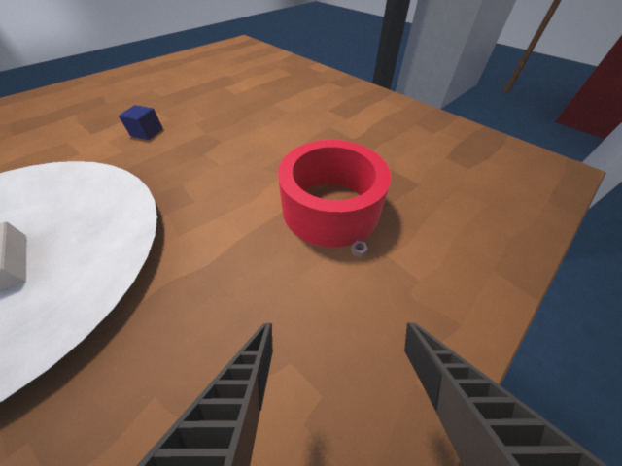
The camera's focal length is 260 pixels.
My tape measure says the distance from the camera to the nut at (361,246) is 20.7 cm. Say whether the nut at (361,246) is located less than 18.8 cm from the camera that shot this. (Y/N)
N
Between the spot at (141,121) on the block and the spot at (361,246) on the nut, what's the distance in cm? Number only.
27.6
